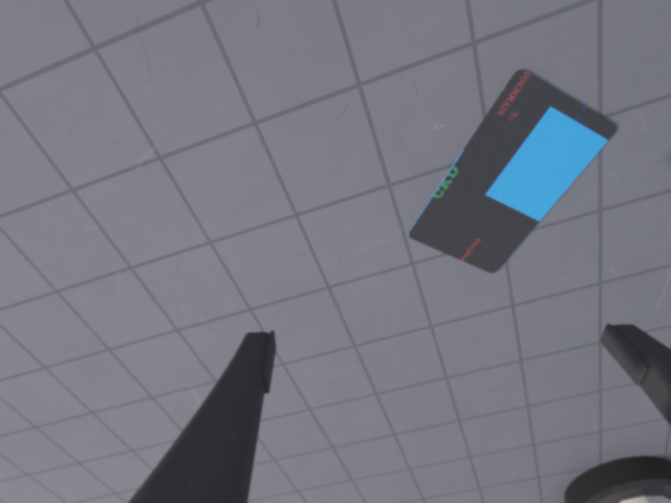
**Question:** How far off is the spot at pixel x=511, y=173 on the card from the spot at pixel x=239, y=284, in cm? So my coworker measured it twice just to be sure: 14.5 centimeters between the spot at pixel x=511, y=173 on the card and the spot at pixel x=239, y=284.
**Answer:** 14.5 centimeters

